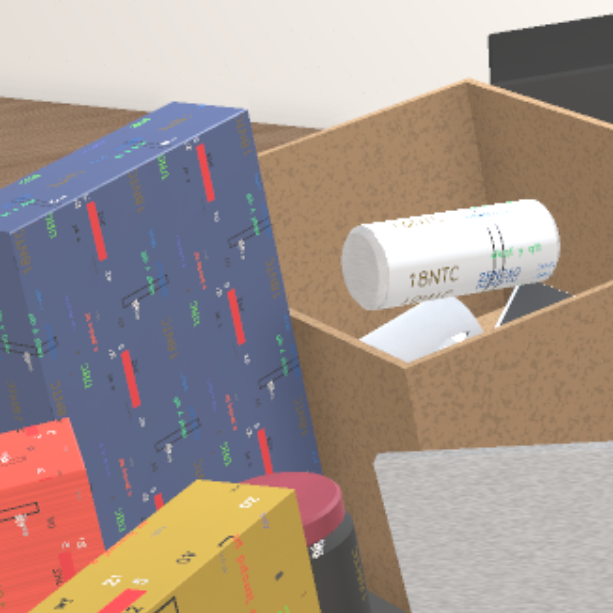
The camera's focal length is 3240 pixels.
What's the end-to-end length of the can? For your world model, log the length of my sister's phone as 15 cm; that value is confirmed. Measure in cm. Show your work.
Distance from the camera ~ 202.7 cm
Endpoints: (342, 271), (558, 236)
Span in pixels = sqrt((558 - 342)**2 + (271 - 236)**2) = 219 px
Actual span = distance from the camera * span in pixels / focal length = 202.7 * 219 / 3240 = 13.7 cm
